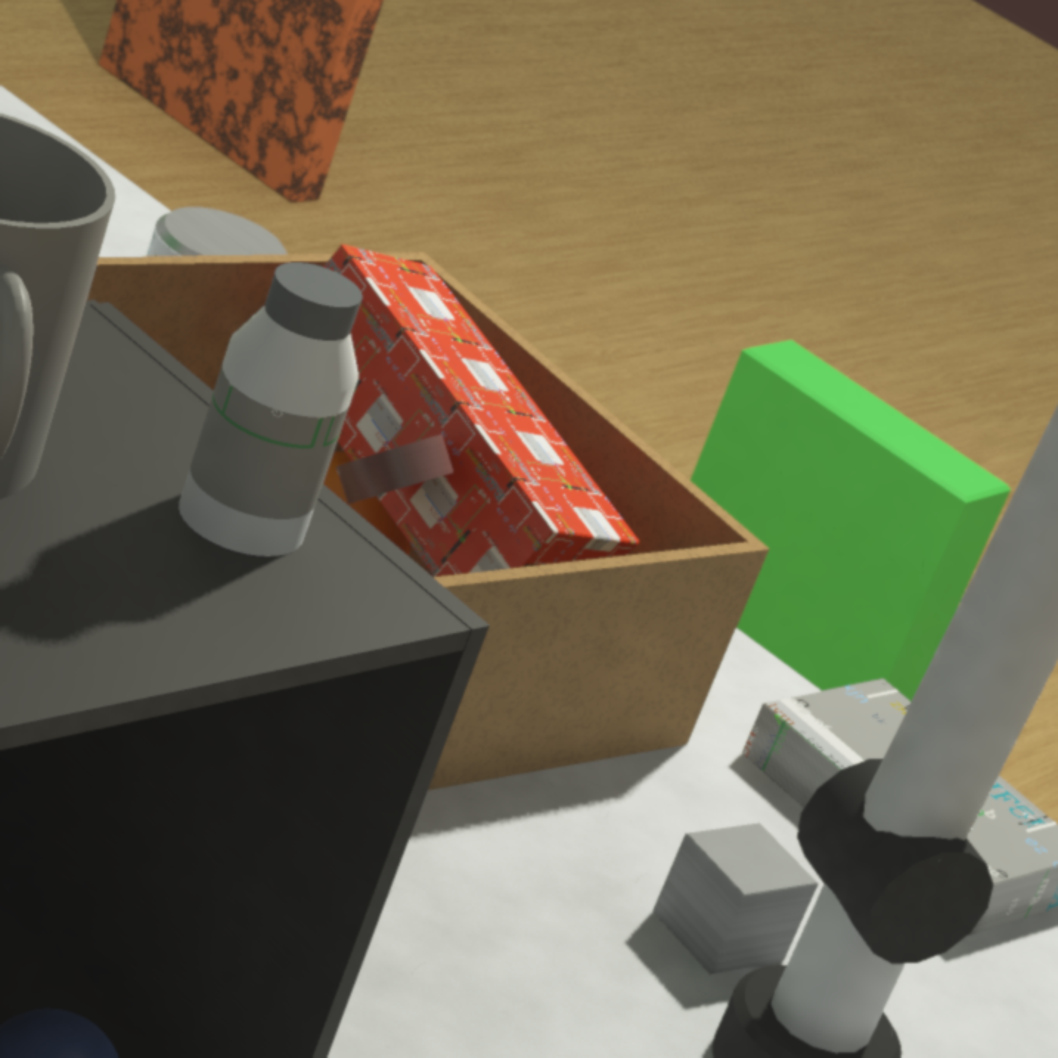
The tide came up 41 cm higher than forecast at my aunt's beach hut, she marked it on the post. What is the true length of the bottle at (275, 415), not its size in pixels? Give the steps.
Depth ≈ 101.9 cm
Endpoints: (231, 547), (324, 269)
Span in pixels = √((324 - 231)² + (547 - 269)²) = 293 px
Focal length ≈ 3020 px
Actual span = depth × span in pixels / focal length = 101.9 × 293 / 3020 = 9.9 cm
